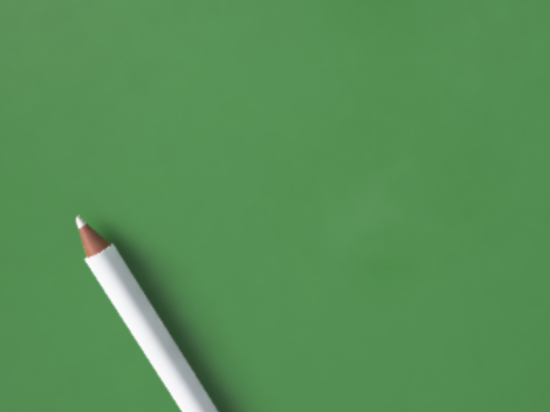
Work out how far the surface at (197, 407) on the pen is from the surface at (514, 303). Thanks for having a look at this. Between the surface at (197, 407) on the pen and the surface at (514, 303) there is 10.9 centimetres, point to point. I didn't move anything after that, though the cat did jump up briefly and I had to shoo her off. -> 10.9 centimetres.
